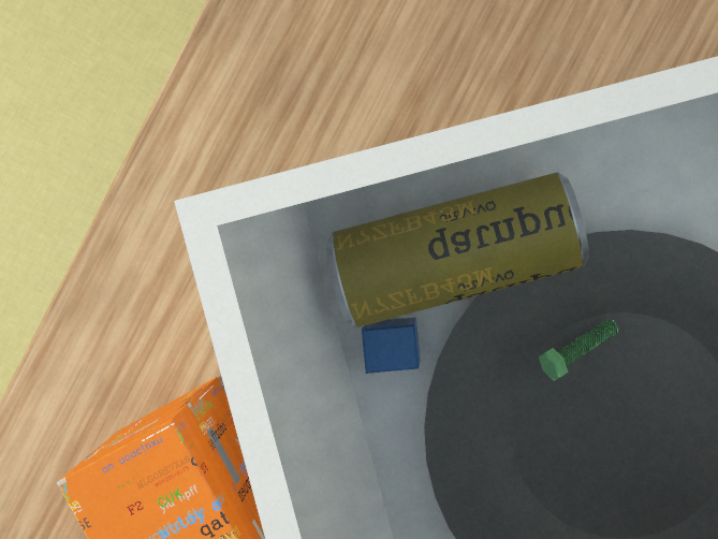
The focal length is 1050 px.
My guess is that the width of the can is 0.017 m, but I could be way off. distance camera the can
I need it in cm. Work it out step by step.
Actual size: about 5.1 cm
Edge pixels: (444, 202), (469, 296)
Apparent size = sqrt((469 - 444)^2 + (296 - 202)^2) = 97 px
Distance = focal length * actual size / apparent size = 1050 * 5.1 / 97 = 55.2 cm
